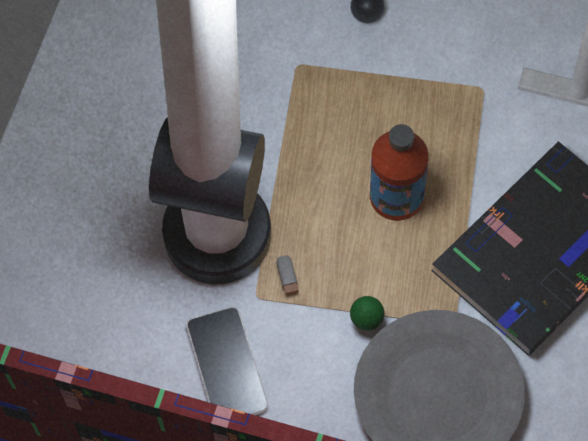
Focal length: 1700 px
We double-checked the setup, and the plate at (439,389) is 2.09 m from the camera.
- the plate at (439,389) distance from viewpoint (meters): 2.09
